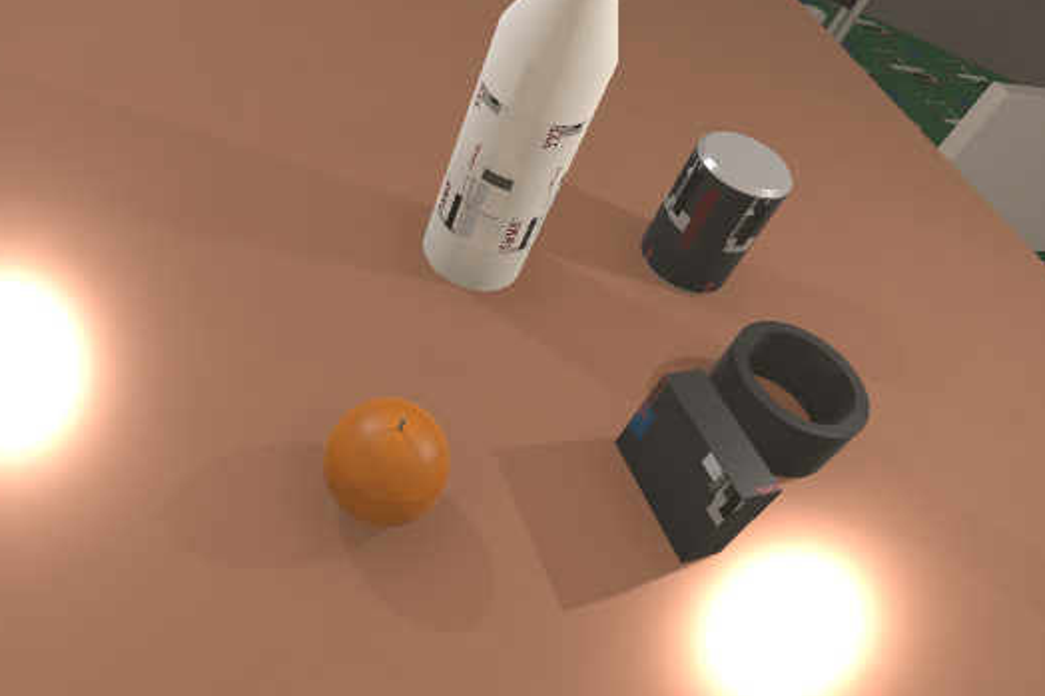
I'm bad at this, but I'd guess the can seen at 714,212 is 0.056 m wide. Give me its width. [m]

Approximately 0.069 m

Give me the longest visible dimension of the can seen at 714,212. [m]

Approximately 0.124 m

